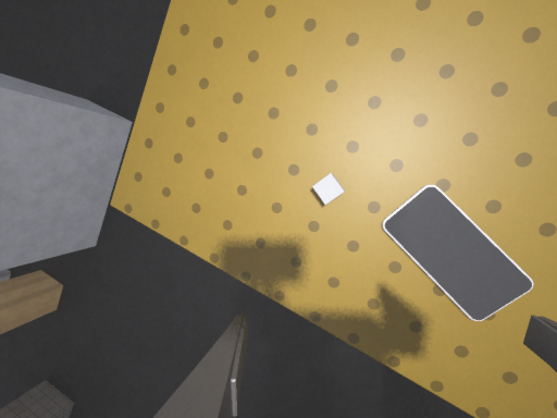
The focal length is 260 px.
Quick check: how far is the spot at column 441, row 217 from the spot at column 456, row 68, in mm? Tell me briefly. Somewhere around 159 millimetres.
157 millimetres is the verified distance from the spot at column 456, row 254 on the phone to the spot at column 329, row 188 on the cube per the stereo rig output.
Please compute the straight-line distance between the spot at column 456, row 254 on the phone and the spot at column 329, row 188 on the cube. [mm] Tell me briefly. 157 millimetres, as you mentioned.
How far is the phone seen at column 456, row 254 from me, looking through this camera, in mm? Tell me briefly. The camera is 290 millimetres from the phone seen at column 456, row 254.
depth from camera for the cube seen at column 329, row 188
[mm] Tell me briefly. 301 millimetres.
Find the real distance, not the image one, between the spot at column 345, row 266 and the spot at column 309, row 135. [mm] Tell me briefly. 170 millimetres
